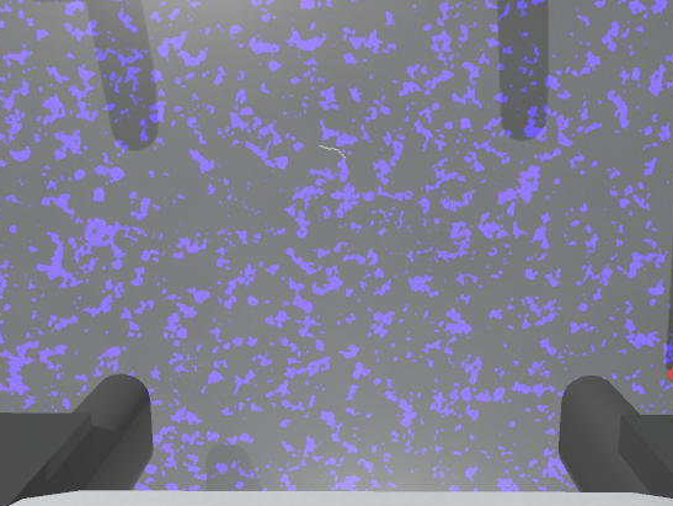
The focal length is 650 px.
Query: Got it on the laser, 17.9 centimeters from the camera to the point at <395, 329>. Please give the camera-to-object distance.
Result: 17.9 centimeters
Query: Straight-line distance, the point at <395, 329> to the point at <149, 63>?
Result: 9.6 centimeters
